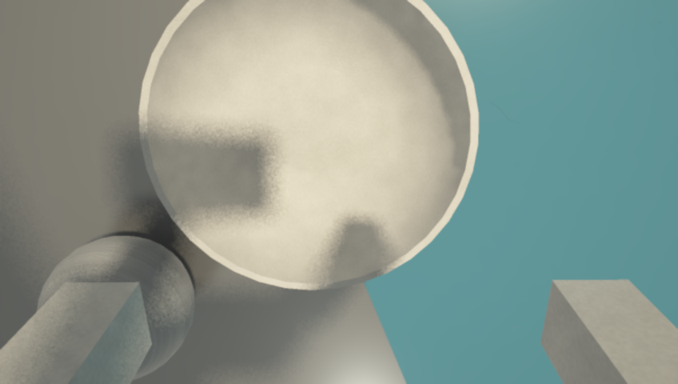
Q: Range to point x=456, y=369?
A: ~275mm
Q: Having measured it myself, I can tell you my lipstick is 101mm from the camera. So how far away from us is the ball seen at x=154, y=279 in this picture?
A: ~206mm
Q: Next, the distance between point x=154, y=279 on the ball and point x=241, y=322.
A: ~74mm
